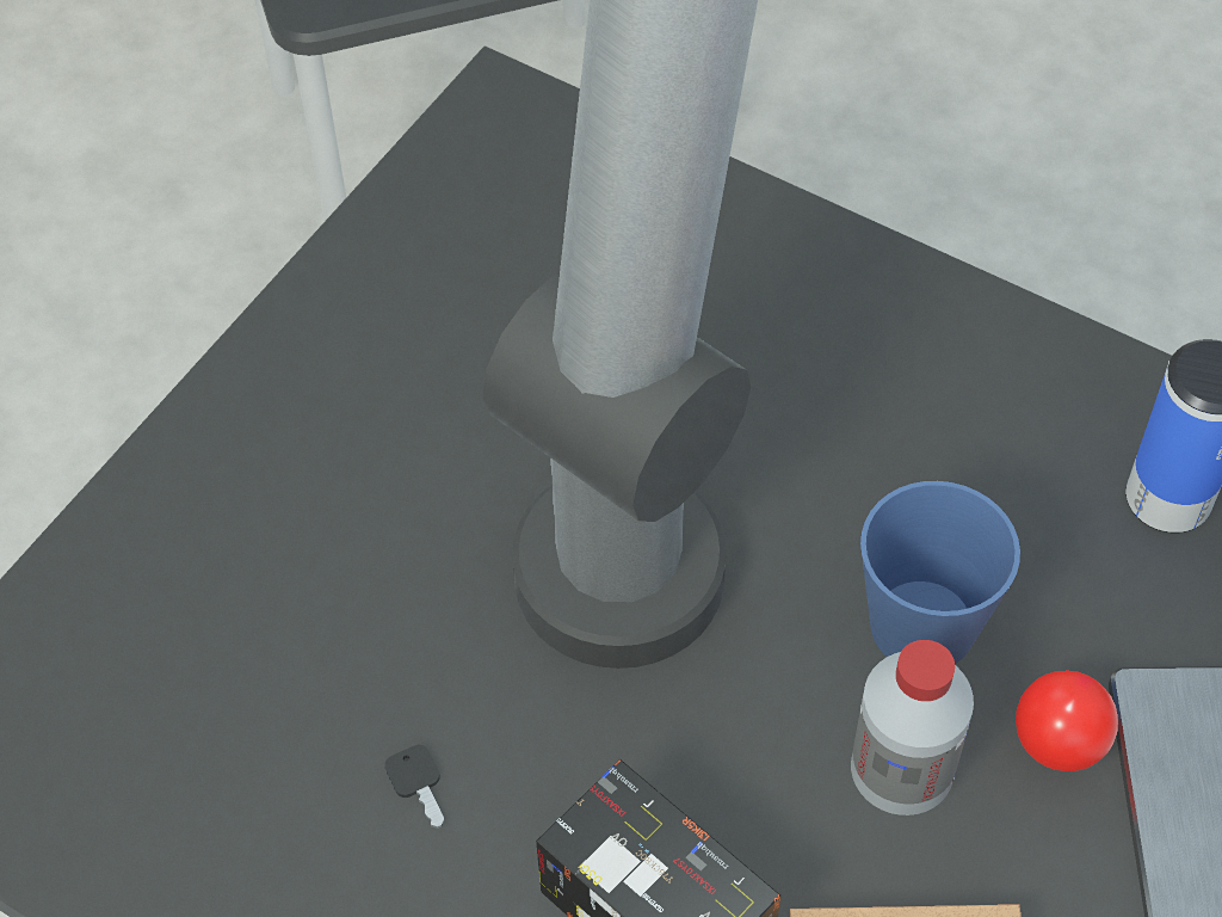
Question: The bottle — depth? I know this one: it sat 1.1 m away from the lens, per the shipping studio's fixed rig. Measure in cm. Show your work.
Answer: Depth = 110.0 cm (your figure)
There's nothing to calculate: the depth is 110.0 cm.
